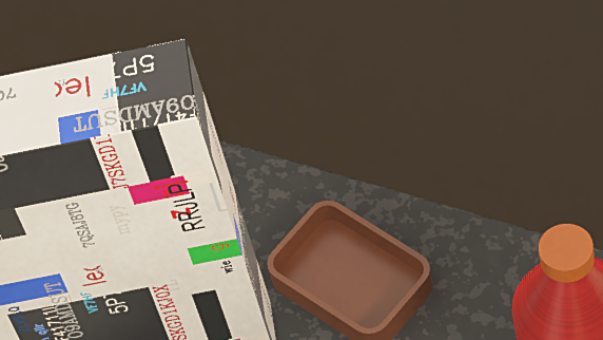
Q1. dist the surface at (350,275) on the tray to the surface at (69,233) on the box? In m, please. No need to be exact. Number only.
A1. 0.3

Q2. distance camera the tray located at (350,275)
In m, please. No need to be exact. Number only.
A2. 1.7

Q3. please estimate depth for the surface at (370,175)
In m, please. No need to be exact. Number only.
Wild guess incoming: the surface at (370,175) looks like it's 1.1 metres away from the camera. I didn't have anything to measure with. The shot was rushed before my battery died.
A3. 2.3

